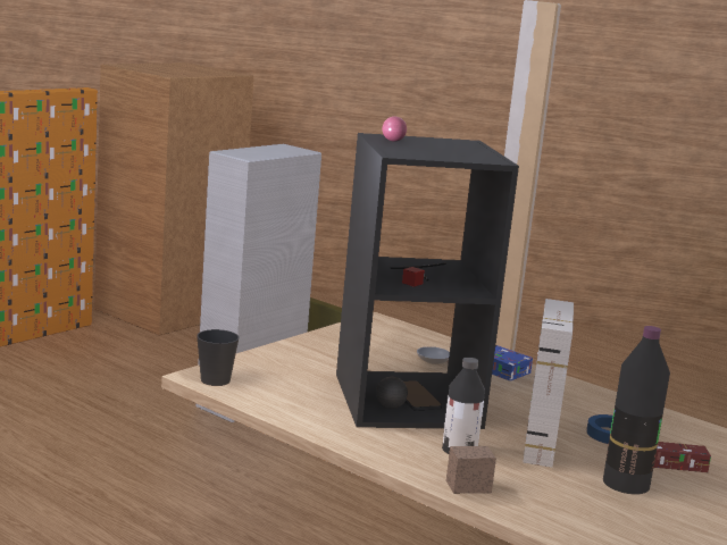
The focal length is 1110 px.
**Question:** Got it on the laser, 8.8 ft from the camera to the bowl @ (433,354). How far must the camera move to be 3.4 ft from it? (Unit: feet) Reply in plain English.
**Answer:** That would be 5.4 ft.

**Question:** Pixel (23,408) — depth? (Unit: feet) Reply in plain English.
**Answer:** The range from the camera to pixel (23,408) is 12.6 ft.

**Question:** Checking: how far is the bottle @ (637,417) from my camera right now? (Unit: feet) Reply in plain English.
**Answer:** Relative to the camera, the bottle @ (637,417) sits at a depth of 6.6 ft.

